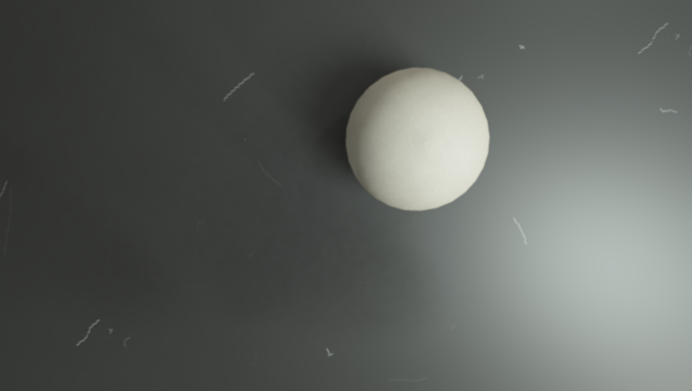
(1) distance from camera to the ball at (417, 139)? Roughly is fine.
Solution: 0.13 metres
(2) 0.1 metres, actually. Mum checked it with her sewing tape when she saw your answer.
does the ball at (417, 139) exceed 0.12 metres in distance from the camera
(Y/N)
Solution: N
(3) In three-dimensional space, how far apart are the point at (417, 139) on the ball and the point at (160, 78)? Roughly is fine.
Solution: 0.07 metres
